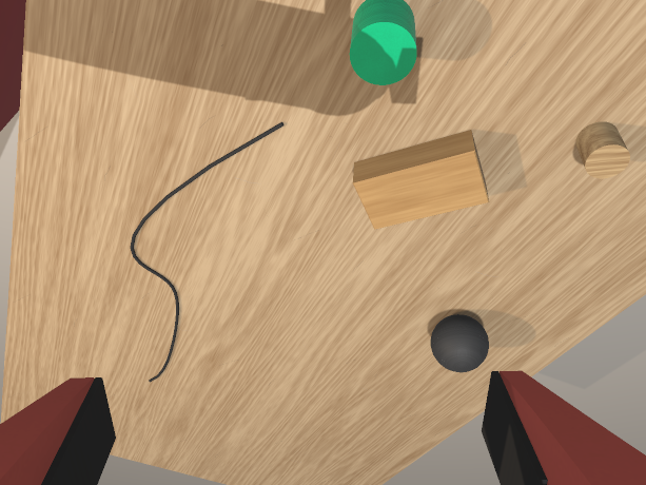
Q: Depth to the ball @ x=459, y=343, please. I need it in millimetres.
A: 535
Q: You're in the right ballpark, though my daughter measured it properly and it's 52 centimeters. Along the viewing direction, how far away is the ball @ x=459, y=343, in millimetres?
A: 520
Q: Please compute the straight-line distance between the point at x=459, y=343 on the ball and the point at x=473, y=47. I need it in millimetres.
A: 269
